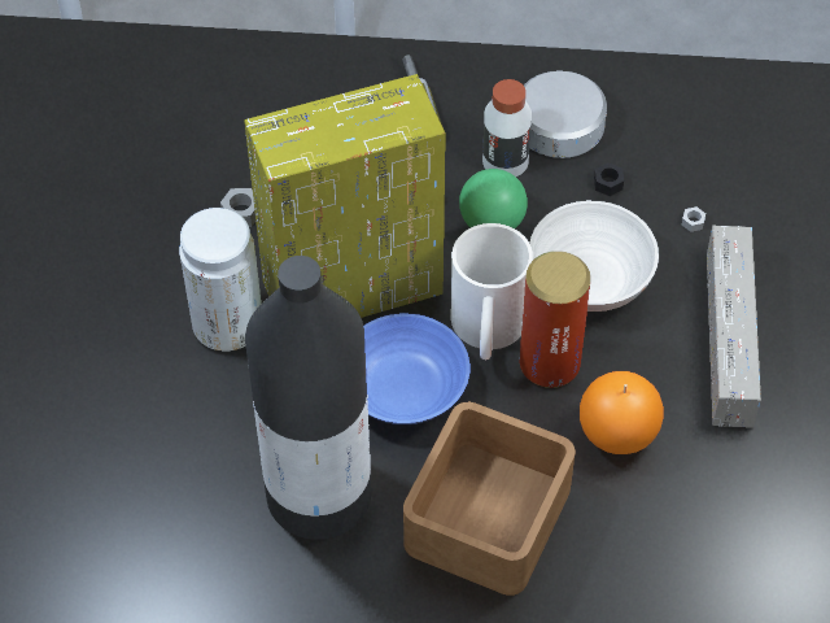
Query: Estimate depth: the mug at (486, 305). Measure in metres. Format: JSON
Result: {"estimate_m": 1.62}
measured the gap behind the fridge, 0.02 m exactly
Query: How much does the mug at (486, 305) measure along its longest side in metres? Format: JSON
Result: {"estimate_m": 0.12}
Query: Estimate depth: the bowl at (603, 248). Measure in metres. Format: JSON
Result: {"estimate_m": 1.75}
